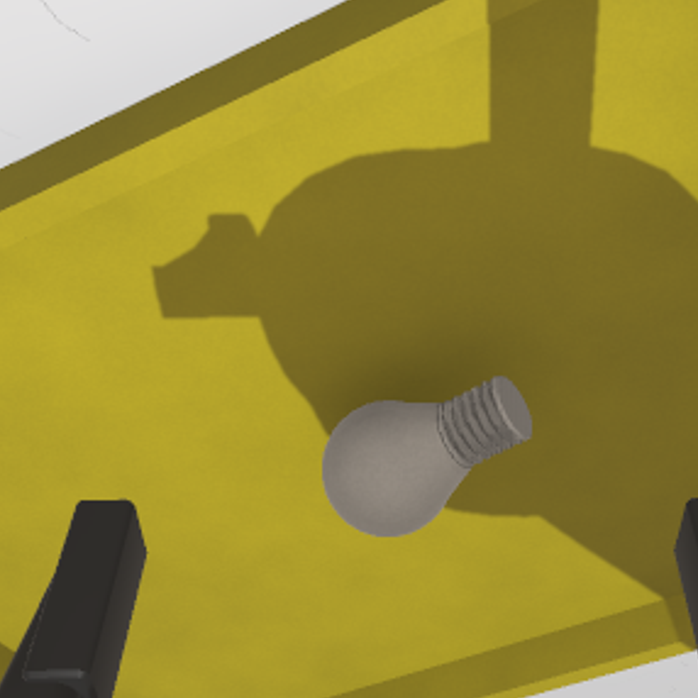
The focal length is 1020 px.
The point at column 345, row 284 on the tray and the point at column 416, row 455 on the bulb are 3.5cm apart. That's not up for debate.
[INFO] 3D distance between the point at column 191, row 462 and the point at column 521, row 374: 7.5cm.
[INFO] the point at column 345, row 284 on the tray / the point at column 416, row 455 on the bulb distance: 3.5cm.
